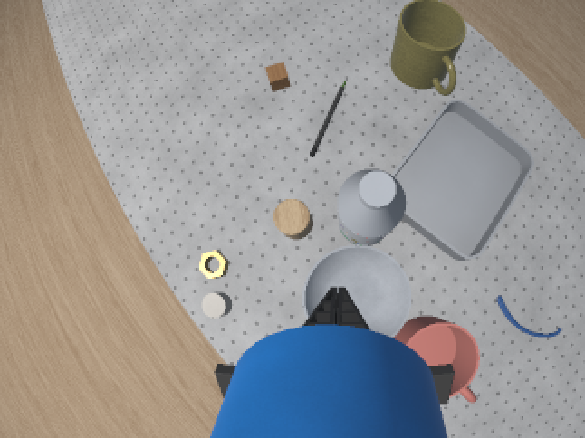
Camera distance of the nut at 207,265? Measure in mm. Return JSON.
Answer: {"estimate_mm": 453}
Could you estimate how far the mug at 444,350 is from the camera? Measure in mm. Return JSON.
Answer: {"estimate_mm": 400}
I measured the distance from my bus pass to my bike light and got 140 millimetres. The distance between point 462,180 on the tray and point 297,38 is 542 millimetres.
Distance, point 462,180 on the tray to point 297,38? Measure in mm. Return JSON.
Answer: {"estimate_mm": 542}
